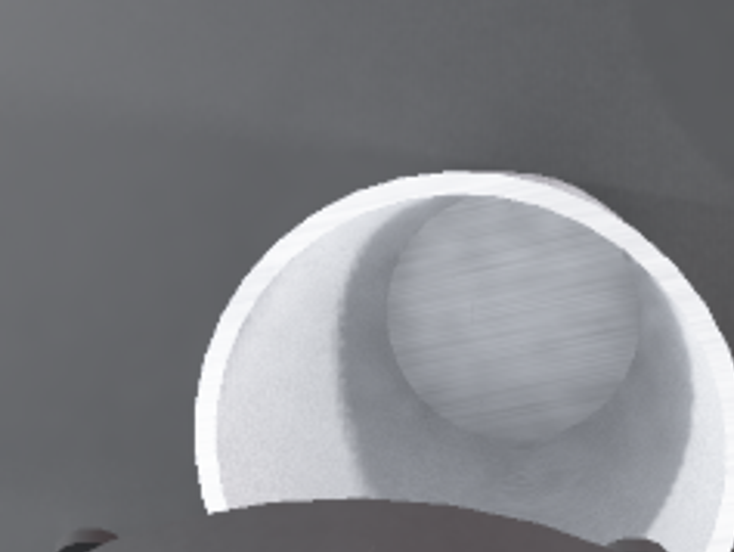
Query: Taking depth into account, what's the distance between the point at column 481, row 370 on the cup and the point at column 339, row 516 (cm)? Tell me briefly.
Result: Roughly 23.4 cm.
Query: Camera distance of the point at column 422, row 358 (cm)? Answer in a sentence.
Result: I'd estimate 33.5 cm.
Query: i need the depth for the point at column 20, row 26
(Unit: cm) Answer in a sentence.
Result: I'd say 34 cm.
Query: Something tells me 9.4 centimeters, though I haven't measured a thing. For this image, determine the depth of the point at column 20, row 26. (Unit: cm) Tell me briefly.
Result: Around 34 cm.
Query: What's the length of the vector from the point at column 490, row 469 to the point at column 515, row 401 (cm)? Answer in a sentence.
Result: They're about 1.8 cm apart.
